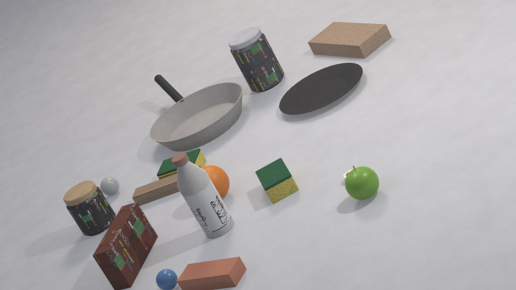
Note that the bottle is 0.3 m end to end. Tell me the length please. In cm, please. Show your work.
Physical span: about 30.0 cm (your figure)
No estimate is needed, so the answer is 30.0 cm.
